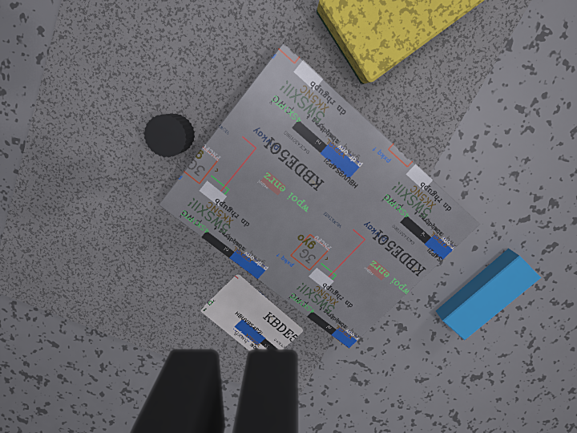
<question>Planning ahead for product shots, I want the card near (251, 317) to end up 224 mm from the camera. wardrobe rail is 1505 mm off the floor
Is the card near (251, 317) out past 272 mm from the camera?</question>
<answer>yes</answer>
